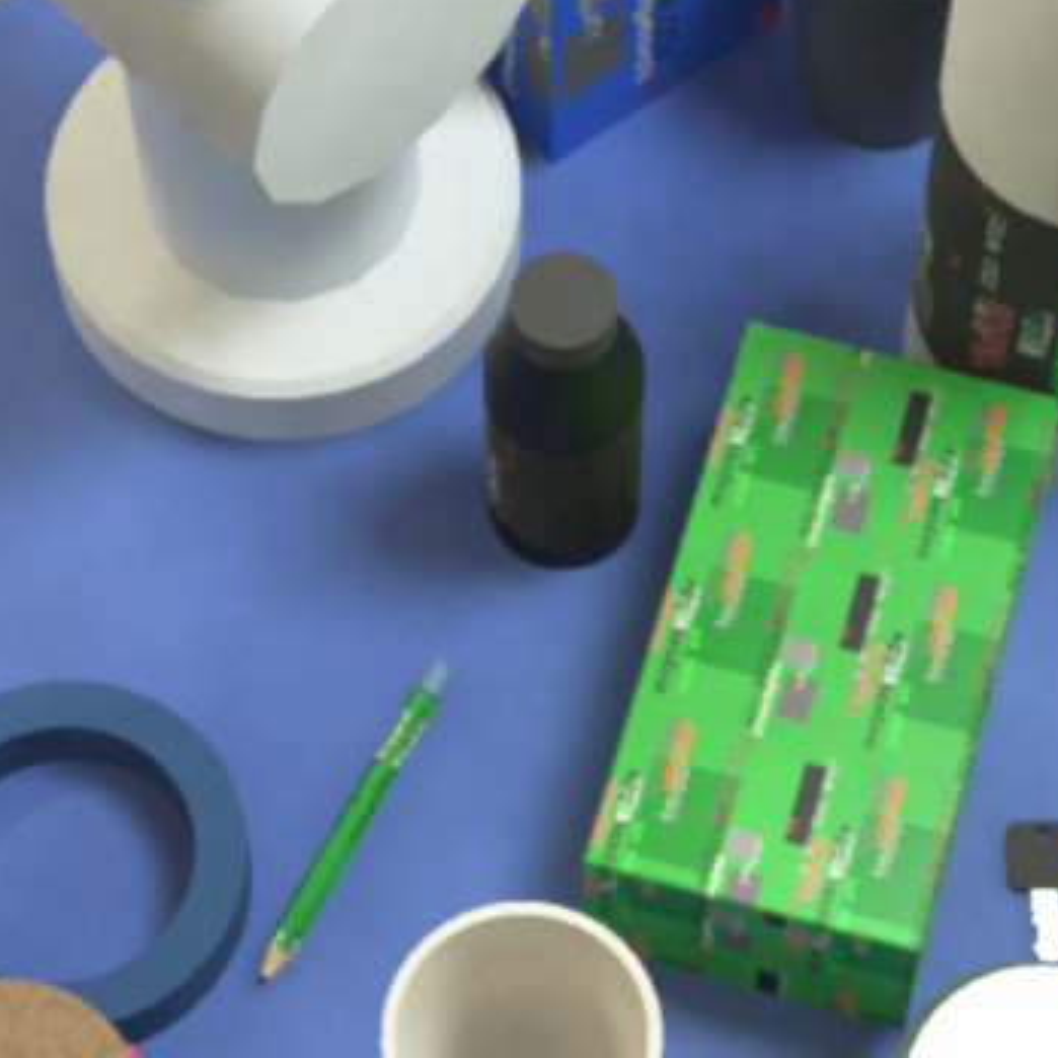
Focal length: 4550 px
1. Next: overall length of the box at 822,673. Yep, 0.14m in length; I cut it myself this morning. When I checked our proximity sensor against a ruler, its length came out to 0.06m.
0.14m
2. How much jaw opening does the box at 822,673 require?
0.07m
